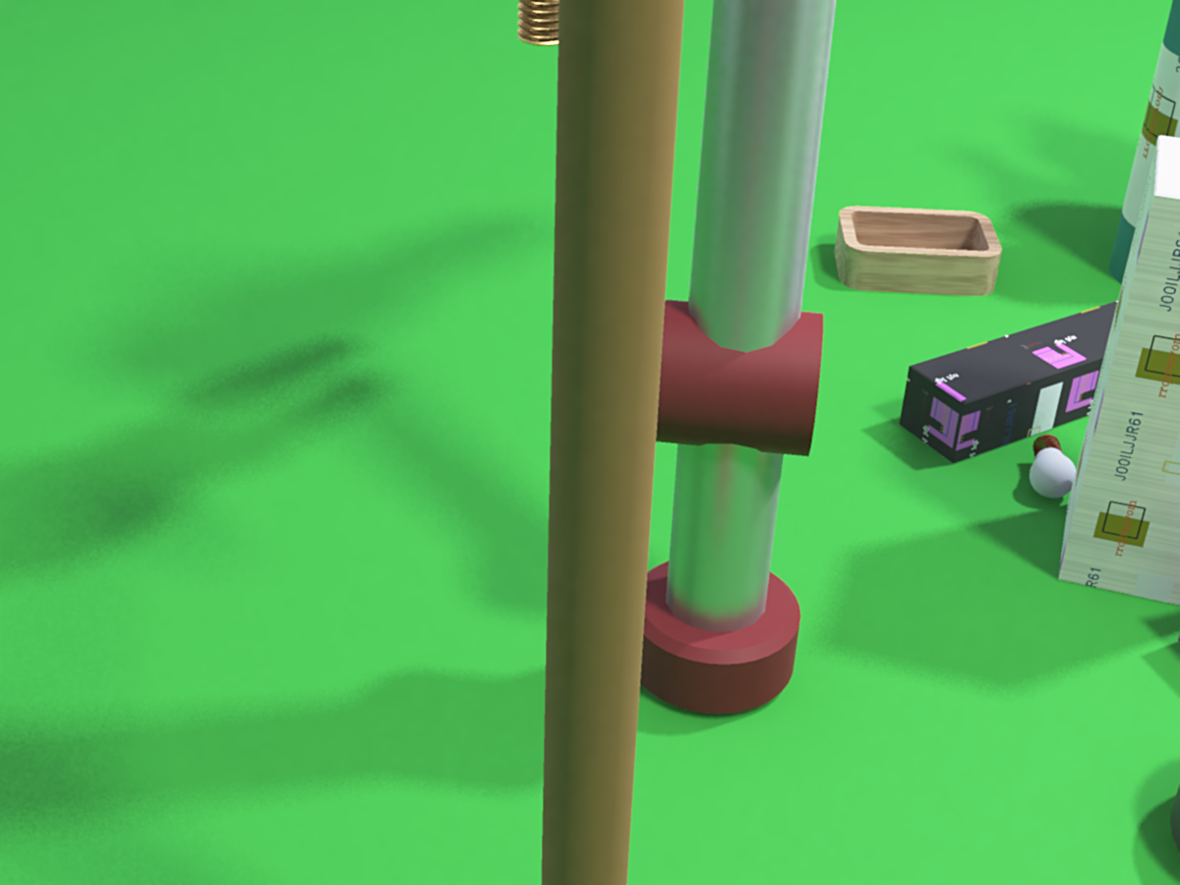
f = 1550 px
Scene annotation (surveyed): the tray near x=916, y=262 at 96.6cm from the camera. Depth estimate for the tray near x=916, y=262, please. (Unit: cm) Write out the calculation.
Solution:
Depth: about 96.6 cm (given)
No estimate is needed, so the answer is 96.6 cm.
